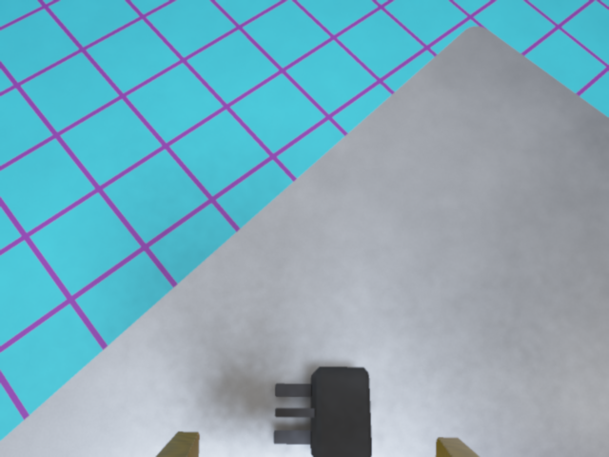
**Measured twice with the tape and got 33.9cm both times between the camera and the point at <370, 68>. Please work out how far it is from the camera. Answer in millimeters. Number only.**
339

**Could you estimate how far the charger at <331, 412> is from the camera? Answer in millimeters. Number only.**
220

